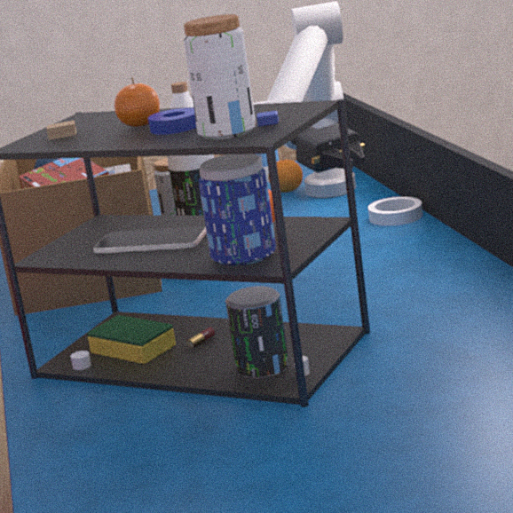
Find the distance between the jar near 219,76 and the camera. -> 139 centimeters.
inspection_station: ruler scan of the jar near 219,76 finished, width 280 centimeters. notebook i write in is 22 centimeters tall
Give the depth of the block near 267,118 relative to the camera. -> 145 centimeters.
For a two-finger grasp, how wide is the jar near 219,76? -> It looks closer to 7 centimeters, so I'd double-check that 280 centimeters.
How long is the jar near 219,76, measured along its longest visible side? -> 15 centimeters.
